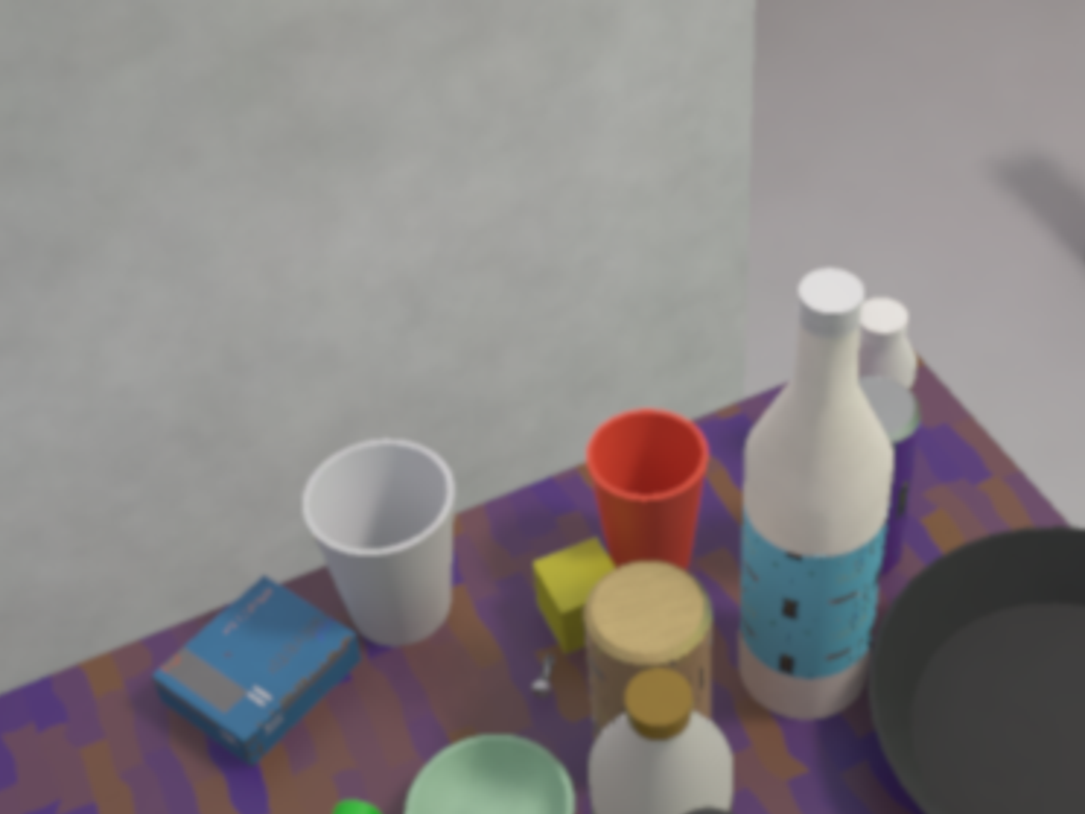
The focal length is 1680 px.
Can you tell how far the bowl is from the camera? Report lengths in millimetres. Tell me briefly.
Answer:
Looks like 928 mm.
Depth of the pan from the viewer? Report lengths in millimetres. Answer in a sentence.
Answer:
I'd estimate 981 mm.
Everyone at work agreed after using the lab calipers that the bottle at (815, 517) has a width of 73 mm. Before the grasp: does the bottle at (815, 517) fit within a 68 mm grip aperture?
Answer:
no
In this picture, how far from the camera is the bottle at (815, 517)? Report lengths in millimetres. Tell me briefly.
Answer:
845 mm from the camera.
